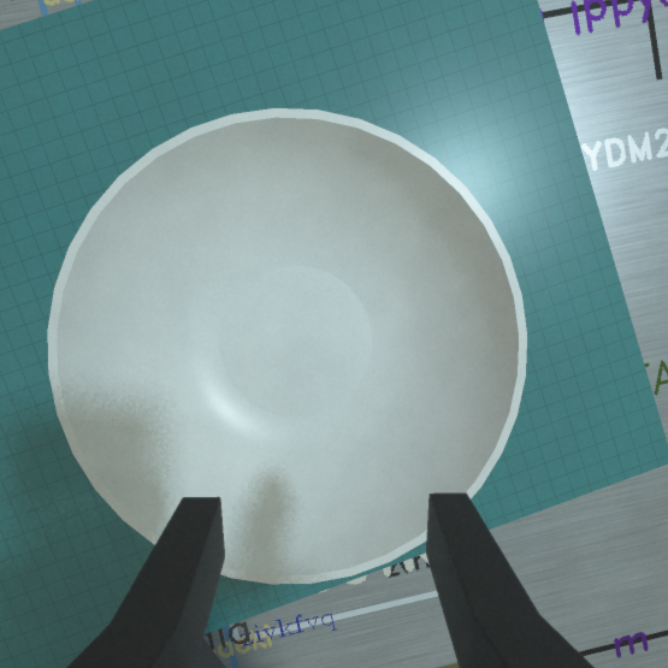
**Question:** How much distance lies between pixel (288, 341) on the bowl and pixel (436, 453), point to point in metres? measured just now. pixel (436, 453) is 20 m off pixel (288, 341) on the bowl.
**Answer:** Roughly 0.077 m. The 20 m figure must have the wrong number or unit.

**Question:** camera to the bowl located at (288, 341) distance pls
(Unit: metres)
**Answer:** 0.215 m

